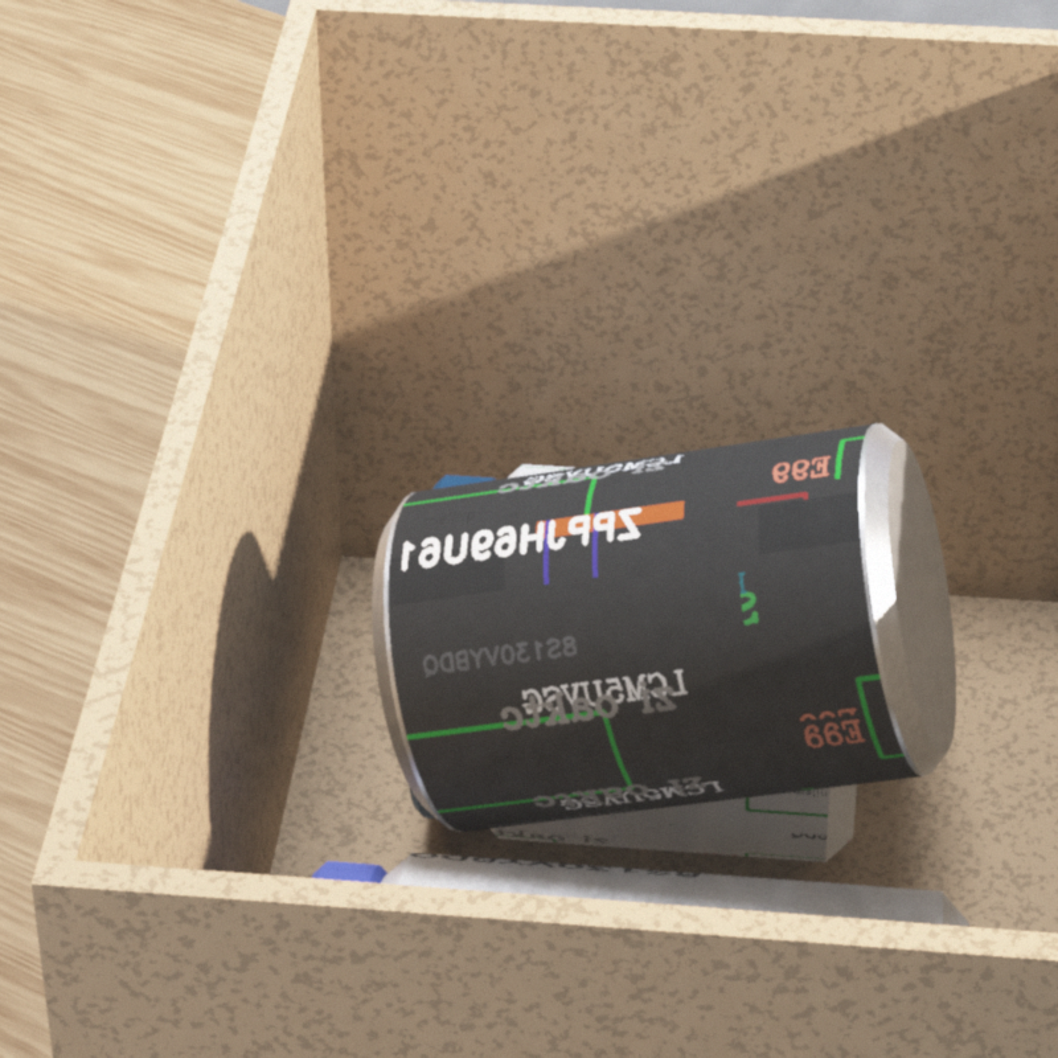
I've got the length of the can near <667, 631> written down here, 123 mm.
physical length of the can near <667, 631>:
123 mm
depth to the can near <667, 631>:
761 mm
